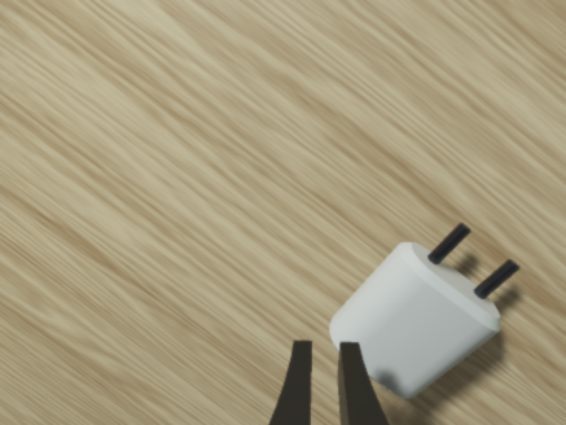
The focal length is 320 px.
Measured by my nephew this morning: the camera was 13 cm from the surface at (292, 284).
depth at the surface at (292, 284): 13 cm
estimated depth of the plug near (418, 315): 9 cm
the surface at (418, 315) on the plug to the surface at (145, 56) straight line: 13 cm
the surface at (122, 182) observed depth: 14 cm
